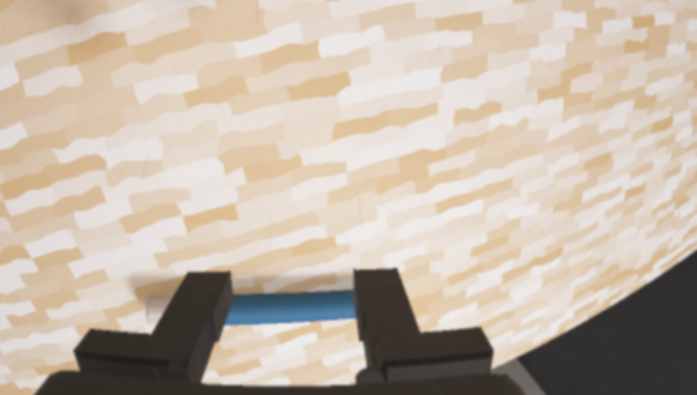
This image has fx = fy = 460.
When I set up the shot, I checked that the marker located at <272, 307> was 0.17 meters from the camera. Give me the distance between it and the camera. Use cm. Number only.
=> 17
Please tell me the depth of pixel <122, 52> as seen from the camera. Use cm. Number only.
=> 12.2
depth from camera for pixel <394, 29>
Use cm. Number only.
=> 14.6
